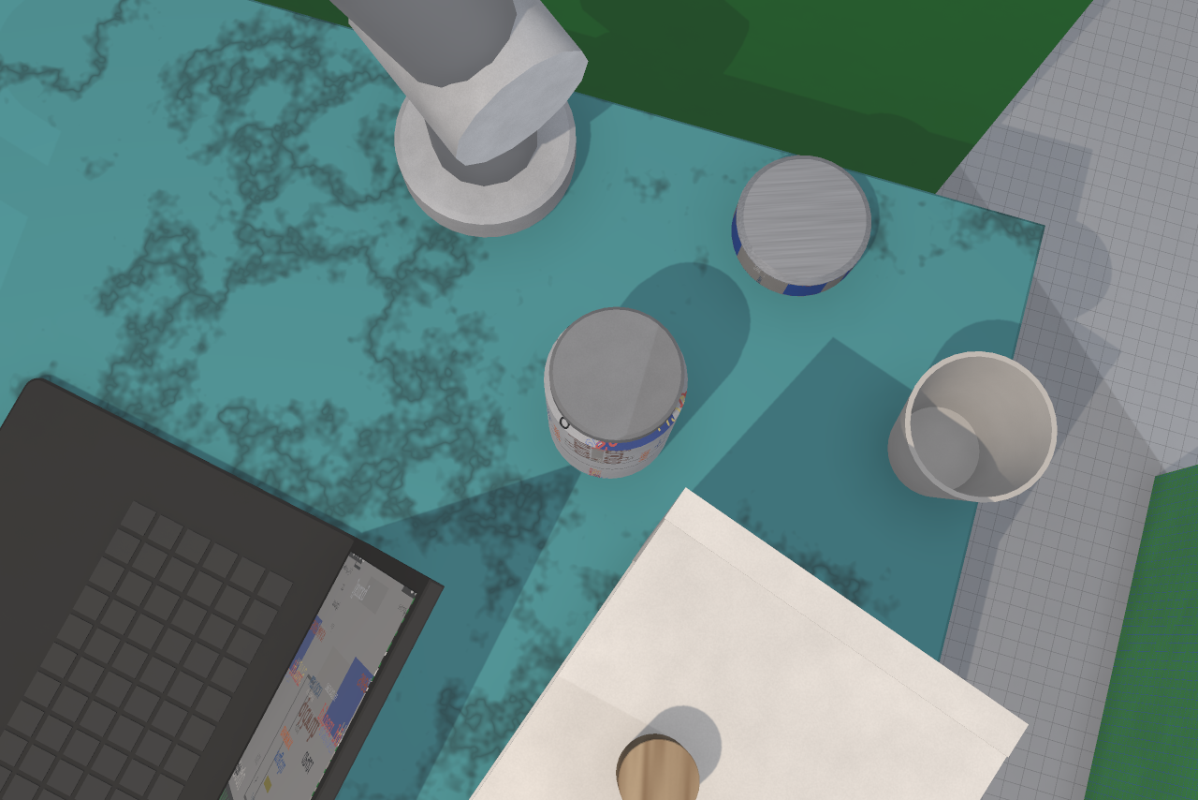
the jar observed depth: 27.5 inches
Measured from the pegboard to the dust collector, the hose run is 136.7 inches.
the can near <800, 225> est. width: 3.3 inches
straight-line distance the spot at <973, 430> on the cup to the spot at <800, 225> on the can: 6.7 inches
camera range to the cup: 33.4 inches
